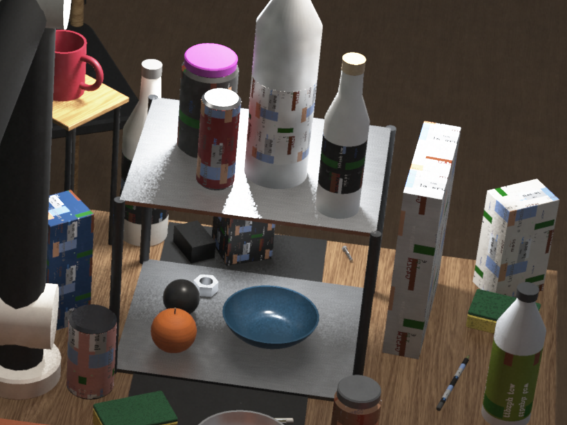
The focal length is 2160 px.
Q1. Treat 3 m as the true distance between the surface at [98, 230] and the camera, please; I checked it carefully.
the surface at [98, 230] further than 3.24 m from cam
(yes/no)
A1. No.

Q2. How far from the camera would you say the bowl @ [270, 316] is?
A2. The bowl @ [270, 316] has a depth from the camera of 2.85 m.

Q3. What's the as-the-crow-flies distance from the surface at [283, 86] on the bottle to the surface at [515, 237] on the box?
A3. The surface at [283, 86] on the bottle and the surface at [515, 237] on the box are 0.48 m apart.

